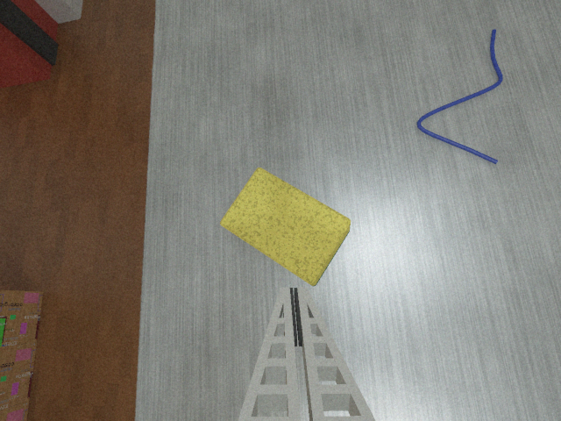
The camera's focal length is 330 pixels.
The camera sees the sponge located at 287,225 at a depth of 25 cm.
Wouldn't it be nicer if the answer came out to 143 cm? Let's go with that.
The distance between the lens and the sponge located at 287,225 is 25 cm.
